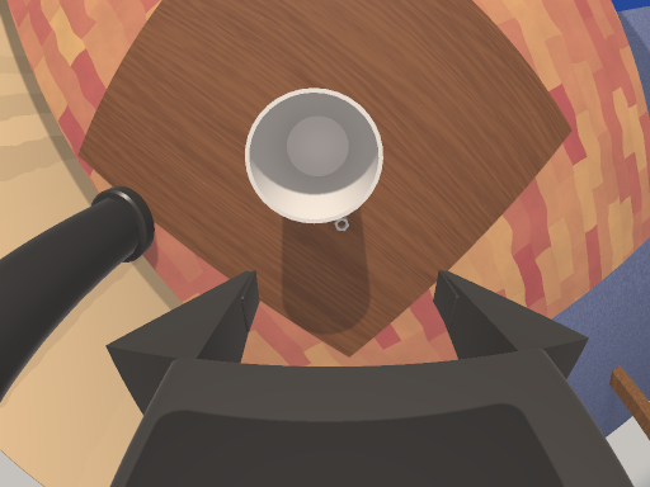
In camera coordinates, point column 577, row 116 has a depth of 25 cm.
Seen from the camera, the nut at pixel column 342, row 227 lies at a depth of 30.5 cm.
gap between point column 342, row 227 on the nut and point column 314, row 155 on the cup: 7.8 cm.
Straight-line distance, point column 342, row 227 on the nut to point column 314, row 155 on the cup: 7.8 cm.
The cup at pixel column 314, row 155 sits 27.9 cm from the camera.
